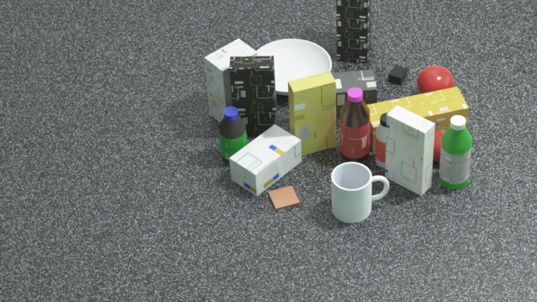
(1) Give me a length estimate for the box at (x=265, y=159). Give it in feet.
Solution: My estimate is 0.5 ft.
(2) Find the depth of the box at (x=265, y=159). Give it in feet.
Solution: Maybe 8.4 ft.
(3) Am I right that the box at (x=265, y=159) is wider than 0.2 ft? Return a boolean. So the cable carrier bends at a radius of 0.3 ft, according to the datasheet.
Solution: true
